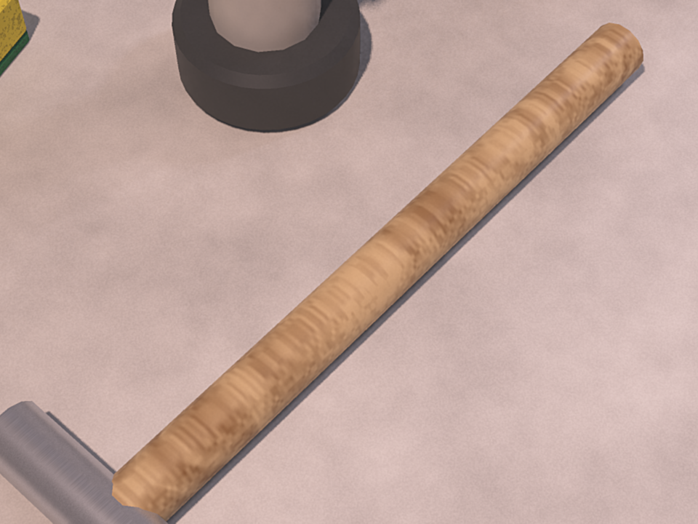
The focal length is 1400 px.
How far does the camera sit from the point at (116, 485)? approx. 19.3 inches
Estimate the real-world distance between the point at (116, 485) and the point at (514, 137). approx. 8.4 inches
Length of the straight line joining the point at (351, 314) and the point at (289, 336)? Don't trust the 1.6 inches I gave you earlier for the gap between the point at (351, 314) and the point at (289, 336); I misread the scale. approx. 1 inch
